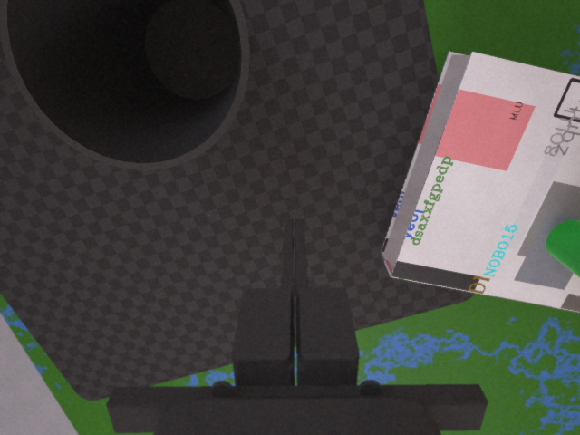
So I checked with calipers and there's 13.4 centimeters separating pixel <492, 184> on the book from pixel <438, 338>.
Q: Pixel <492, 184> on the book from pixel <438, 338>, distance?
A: 13.4 centimeters
